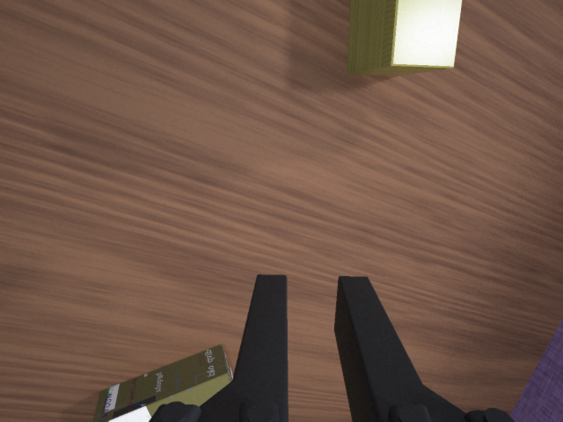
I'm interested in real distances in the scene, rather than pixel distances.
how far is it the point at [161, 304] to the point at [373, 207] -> 7.9 inches
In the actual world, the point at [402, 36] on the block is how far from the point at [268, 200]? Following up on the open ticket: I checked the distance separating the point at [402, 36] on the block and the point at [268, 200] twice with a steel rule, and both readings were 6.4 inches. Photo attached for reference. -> 6.4 inches
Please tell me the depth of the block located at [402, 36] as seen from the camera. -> 9.5 inches
